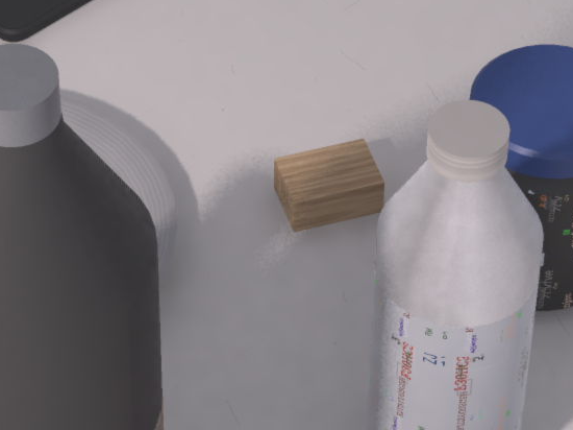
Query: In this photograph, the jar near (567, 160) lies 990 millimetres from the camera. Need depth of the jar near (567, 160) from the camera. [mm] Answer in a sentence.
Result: The jar near (567, 160) is at a depth of 990 millimetres.
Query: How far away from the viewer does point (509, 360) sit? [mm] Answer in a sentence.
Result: Along the camera's viewing axis, point (509, 360) is 942 millimetres out.
